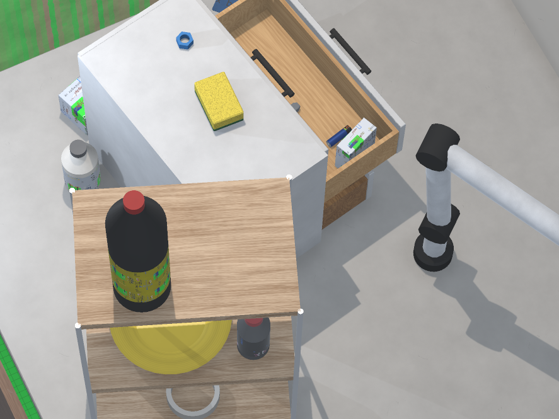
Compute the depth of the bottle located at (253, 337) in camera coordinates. 3.65 m
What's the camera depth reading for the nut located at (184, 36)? 3.9 m
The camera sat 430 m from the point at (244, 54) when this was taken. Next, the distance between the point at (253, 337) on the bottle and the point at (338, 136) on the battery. 0.57 m
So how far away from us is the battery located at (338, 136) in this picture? 4.08 m
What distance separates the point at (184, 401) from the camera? 4 m
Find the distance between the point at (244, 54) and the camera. It looks closer to 3.91 m, so I'd double-check that 430 m.
